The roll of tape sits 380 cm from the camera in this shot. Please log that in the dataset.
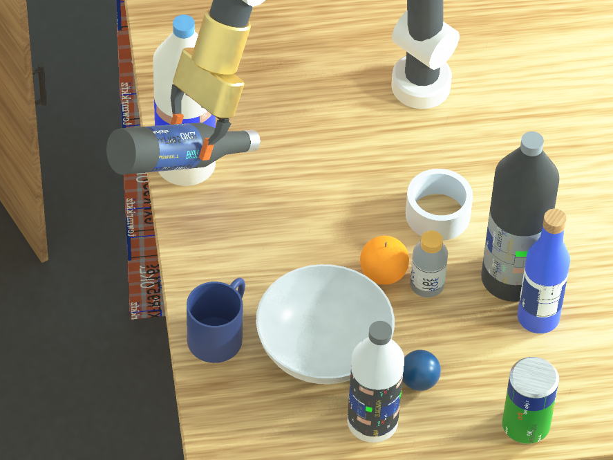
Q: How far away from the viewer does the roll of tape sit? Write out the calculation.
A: Distance from the camera = 380.0 cm, as given
Answer: 380.0 cm
